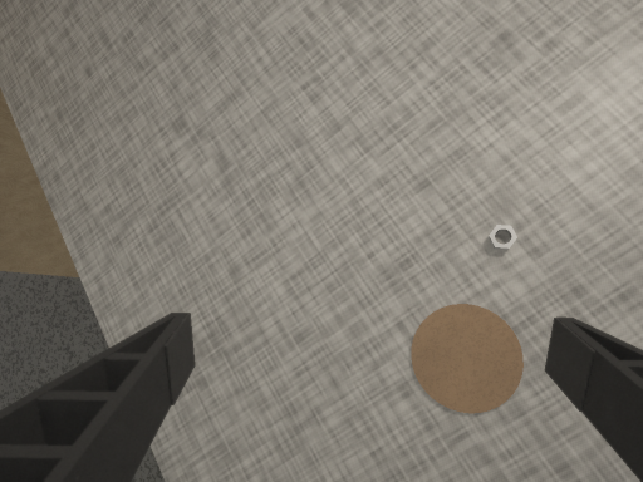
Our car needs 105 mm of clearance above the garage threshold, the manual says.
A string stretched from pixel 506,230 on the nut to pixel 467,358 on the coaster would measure 113 mm.
